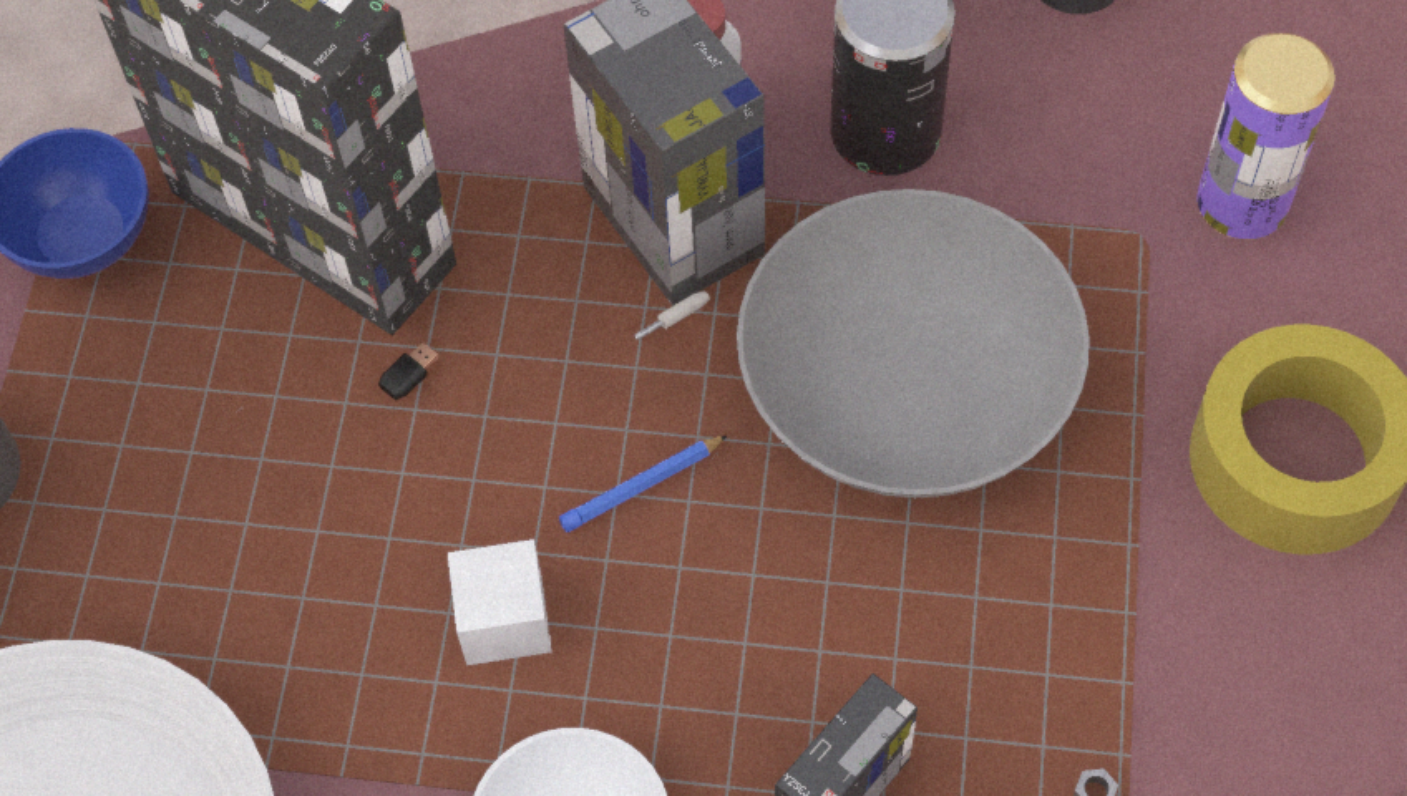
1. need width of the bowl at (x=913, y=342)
about 19 cm
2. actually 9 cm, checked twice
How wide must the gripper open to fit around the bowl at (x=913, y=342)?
9 cm
